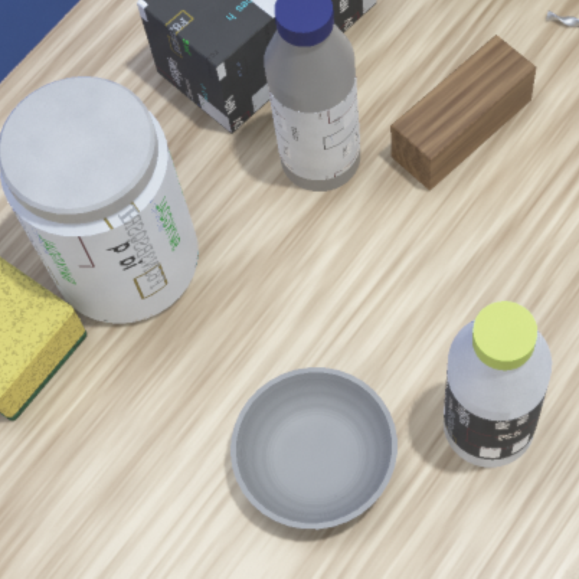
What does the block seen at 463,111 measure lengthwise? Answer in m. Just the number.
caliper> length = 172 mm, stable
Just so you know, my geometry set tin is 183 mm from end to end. 0.172
